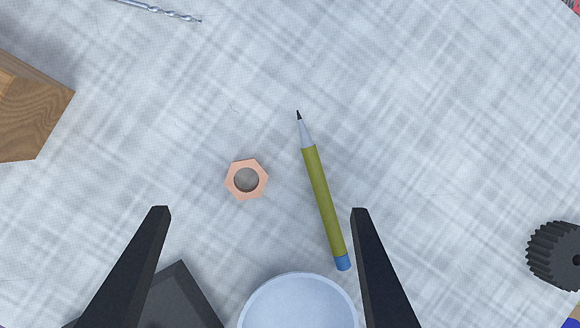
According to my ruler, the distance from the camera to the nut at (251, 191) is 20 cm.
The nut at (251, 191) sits 20 cm from the camera.
